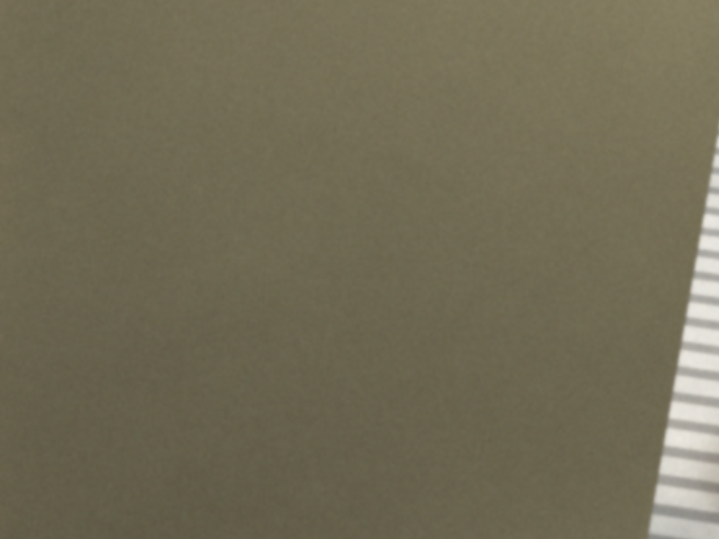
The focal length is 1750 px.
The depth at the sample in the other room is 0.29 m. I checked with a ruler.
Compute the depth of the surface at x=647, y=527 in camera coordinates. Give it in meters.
0.657
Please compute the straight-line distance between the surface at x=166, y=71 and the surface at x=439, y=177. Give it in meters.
0.09
